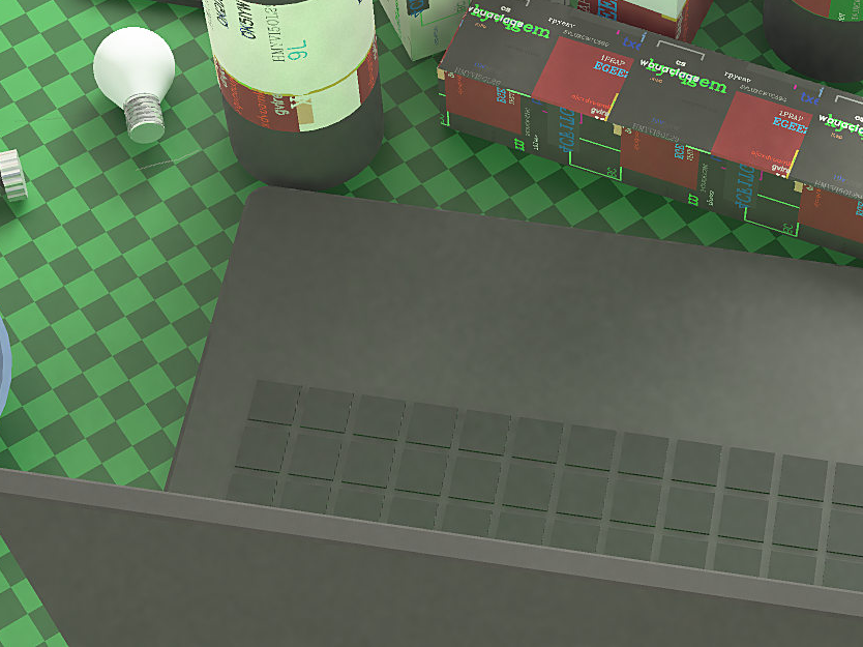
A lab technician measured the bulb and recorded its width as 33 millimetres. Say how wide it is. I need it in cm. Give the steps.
Real size = 3.3 cm (your figure)
So the width is 3.3 cm.
